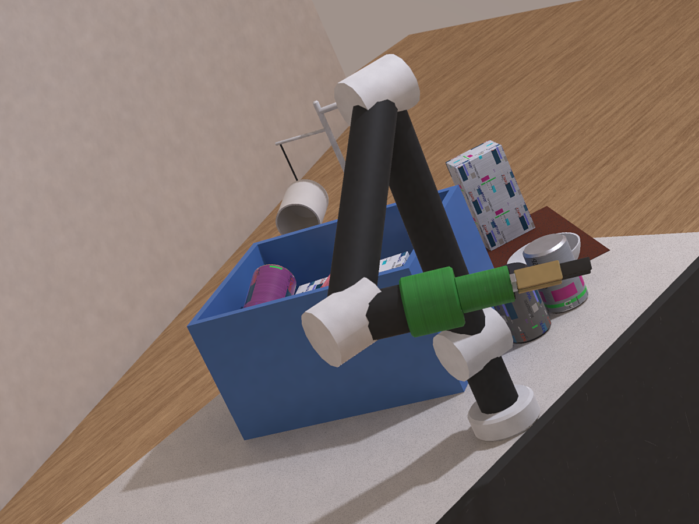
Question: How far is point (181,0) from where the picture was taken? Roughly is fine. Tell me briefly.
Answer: Roughly 6.7 m.

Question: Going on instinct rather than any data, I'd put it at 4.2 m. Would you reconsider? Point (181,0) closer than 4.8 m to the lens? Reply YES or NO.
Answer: NO

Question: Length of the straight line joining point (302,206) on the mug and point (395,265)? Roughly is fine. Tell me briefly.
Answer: 0.4 m

